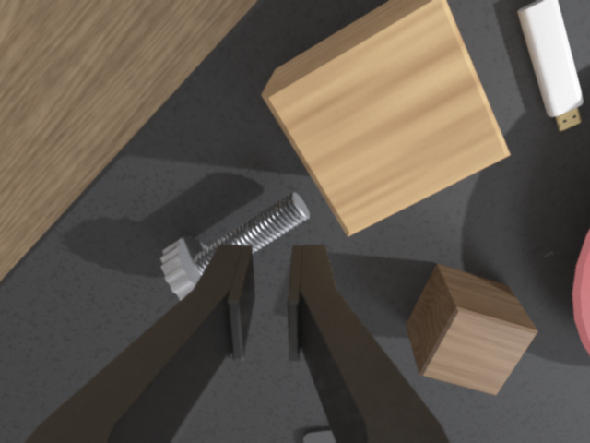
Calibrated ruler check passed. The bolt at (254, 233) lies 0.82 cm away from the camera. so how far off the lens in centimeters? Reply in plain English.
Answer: That 0.82 cm doesn't fit this picture. I'd estimate 18.3 cm.
